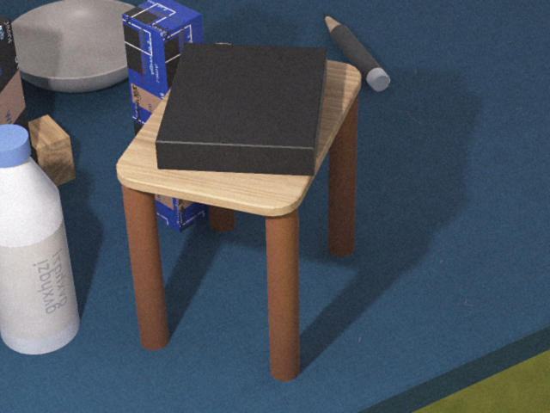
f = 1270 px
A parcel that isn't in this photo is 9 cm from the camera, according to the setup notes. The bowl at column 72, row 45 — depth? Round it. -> 122 cm
